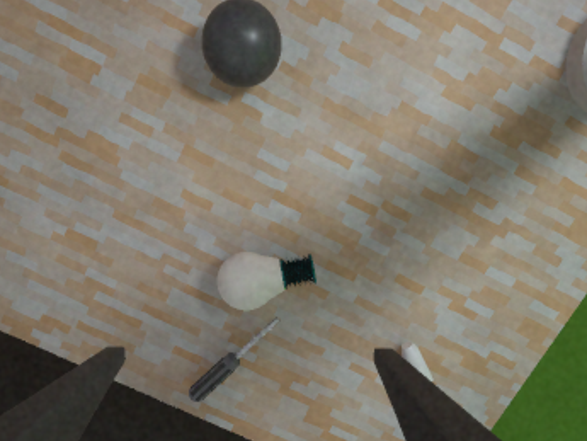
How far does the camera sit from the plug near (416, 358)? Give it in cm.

33.9 centimeters

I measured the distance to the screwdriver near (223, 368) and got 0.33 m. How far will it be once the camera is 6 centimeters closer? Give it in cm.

27 centimeters

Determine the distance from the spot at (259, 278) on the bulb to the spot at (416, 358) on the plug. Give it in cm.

16 centimeters

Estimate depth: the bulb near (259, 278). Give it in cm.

29.2 centimeters

